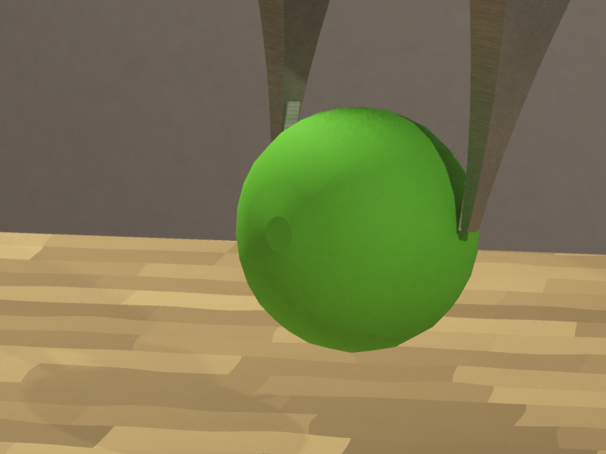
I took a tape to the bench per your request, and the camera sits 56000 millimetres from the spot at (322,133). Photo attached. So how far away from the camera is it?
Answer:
About 887 millimetres, going by the photo. Is 56000 millimetres a typo?
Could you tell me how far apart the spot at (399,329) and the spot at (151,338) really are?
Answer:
Straight line: 273 millimetres.
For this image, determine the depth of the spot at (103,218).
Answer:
It's 3893 millimetres away.
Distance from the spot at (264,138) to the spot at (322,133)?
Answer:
About 2879 millimetres apart.
